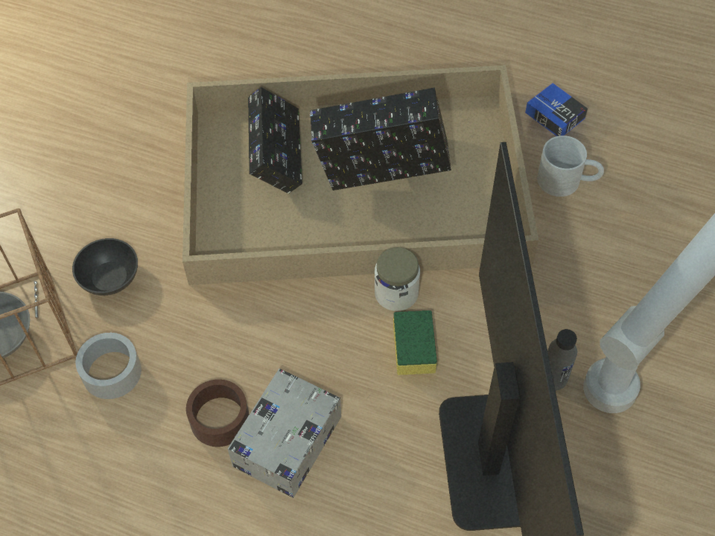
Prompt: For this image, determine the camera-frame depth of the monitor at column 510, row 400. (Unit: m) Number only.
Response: 1.4

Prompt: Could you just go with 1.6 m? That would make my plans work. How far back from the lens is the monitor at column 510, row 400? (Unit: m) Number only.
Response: 1.4

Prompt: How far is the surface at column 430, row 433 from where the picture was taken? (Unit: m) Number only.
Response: 1.7

